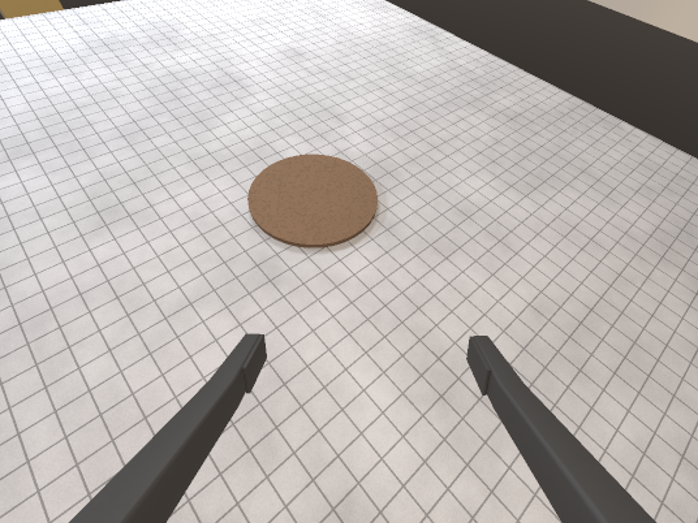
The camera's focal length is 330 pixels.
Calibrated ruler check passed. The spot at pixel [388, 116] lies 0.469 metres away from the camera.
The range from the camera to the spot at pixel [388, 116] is 0.469 metres.
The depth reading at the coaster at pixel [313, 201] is 0.357 metres.
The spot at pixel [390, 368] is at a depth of 0.259 metres.
